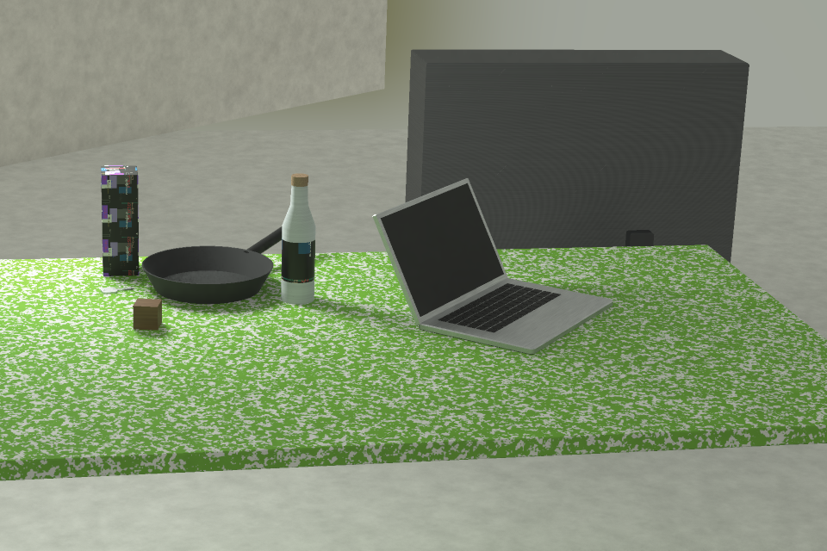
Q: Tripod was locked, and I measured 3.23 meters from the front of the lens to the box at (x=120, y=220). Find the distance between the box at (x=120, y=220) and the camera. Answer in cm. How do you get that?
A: Depth = 323.0 cm (from the question)
No estimate is needed, so the answer is 323.0 cm.
